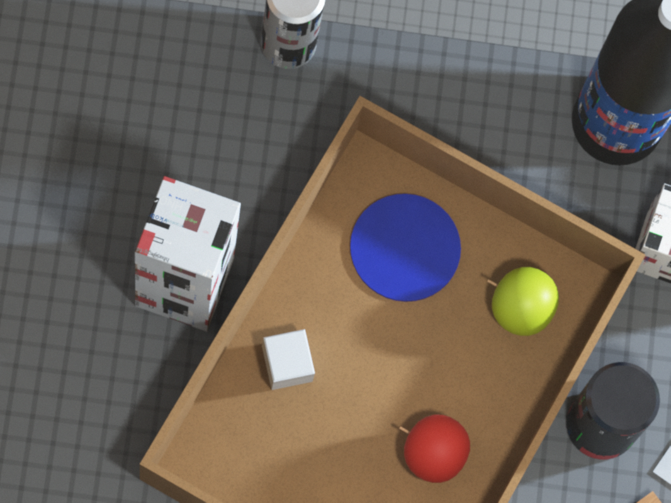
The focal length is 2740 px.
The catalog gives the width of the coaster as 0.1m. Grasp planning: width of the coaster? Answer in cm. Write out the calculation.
Real size: about 10.0 cm (from the question)
There's nothing to calculate: the width is 10.0 cm.
